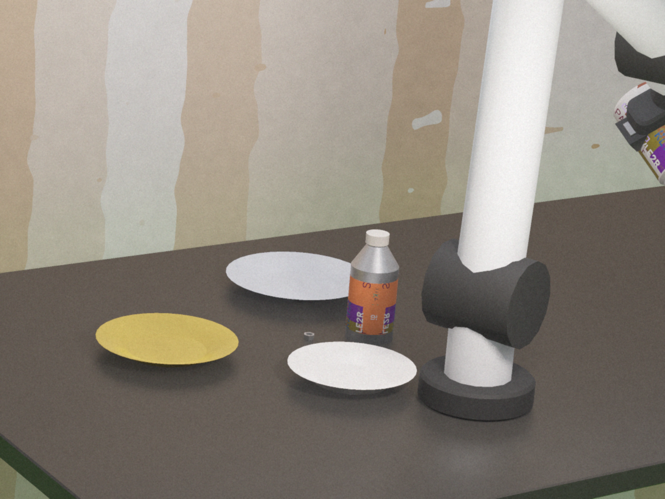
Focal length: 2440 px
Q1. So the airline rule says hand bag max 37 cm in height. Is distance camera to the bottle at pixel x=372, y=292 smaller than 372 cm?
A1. Yep.

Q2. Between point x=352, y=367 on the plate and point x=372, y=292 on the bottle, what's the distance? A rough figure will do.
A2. 12 cm.

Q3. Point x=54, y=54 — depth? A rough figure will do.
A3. 340 cm.

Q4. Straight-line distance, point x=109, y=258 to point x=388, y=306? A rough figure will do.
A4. 58 cm.

